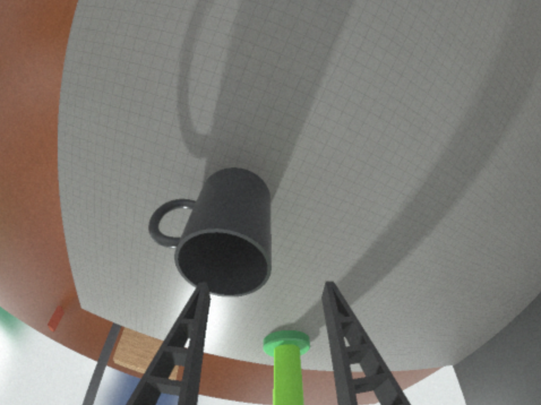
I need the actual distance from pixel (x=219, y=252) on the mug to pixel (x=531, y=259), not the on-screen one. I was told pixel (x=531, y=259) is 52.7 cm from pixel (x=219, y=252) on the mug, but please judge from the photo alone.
About 67.5 cm.
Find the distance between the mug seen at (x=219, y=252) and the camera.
About 25.4 cm.
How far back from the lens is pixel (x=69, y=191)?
About 27.1 cm.
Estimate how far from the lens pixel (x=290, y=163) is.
About 25.7 cm.
